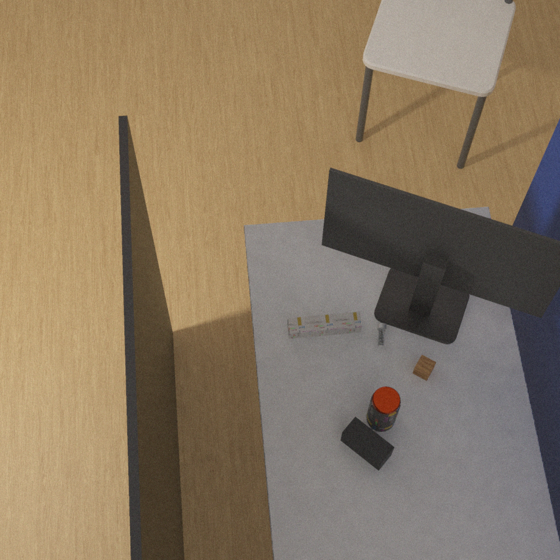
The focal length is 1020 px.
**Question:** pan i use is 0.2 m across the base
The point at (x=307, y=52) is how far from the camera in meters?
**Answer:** 3.89

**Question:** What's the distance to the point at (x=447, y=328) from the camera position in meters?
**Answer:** 2.61

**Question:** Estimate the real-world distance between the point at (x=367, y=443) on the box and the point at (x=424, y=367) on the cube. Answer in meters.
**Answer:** 0.26

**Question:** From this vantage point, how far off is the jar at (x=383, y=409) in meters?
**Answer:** 2.37

